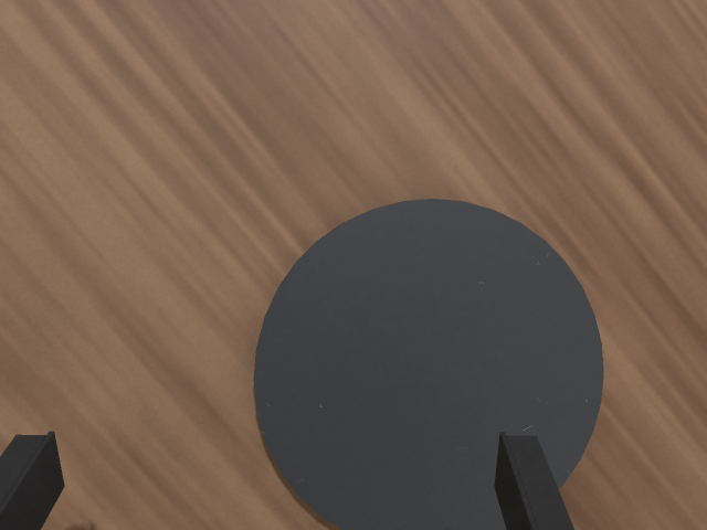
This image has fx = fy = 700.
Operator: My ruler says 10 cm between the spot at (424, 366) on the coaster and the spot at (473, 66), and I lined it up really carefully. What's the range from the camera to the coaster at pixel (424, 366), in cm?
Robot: 23 cm.
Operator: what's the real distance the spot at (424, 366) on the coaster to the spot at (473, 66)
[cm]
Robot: According to the information above, 10 cm.
